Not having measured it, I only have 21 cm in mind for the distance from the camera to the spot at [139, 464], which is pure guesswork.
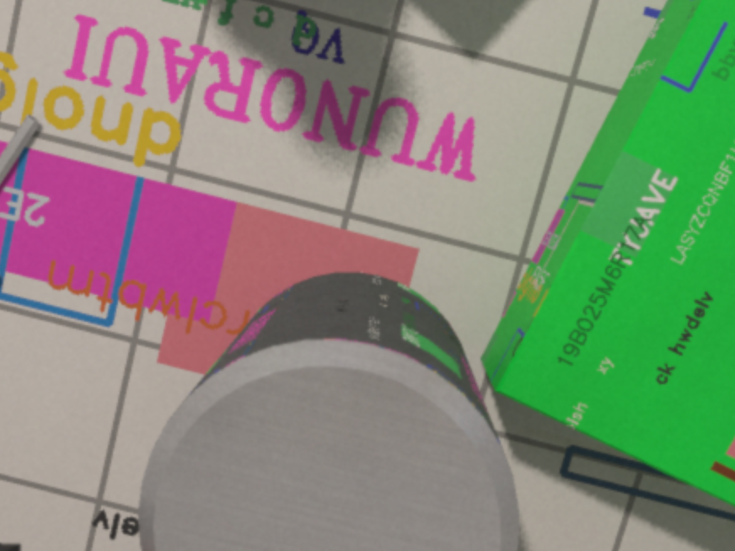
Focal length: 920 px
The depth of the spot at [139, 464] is 29 cm.
